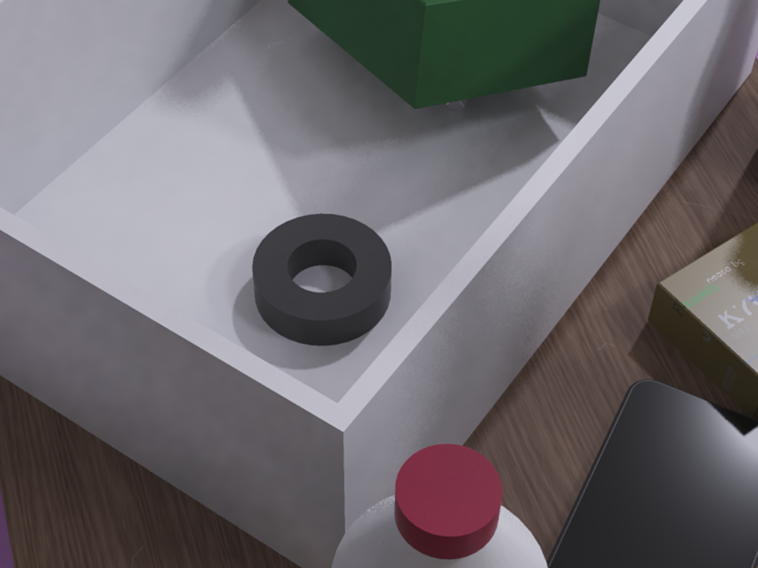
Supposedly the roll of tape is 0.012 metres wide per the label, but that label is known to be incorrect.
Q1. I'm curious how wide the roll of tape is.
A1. My estimate is 0.063 metres.

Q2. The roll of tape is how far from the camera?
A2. I'd say 0.642 metres.

